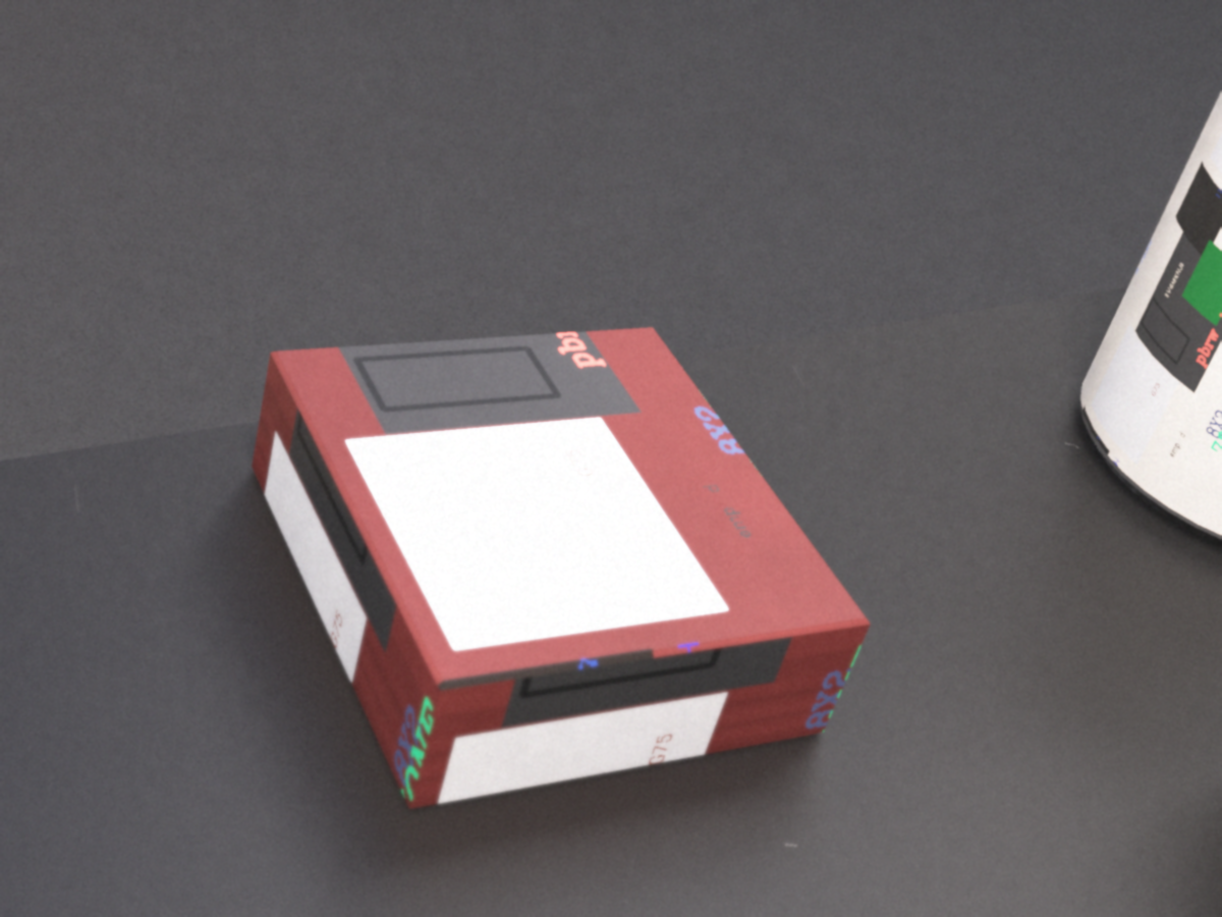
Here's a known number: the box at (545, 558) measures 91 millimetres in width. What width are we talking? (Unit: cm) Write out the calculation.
True size = 9.1 cm (as stated)
So the width is 9.1 cm.
